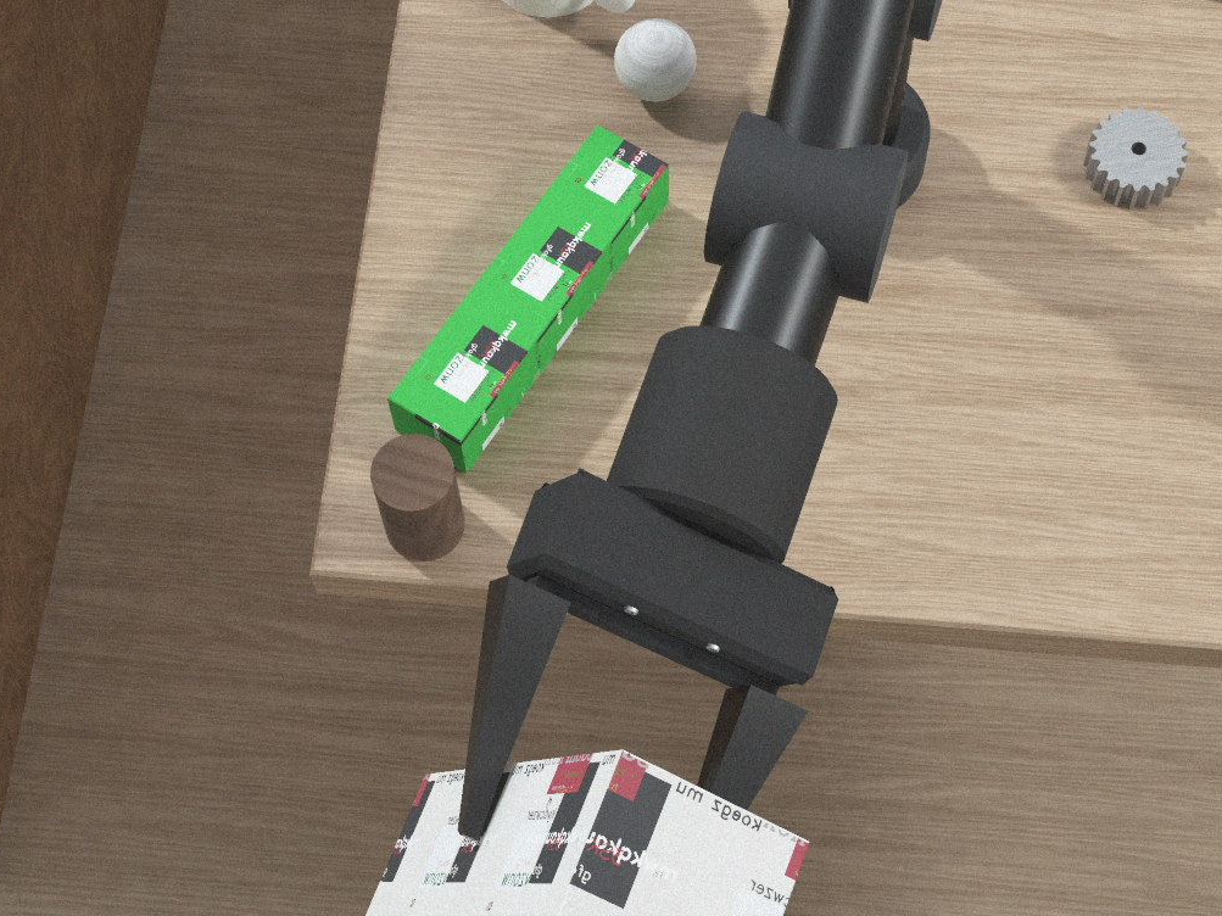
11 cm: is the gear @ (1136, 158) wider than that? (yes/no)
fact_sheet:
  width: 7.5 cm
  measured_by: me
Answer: no
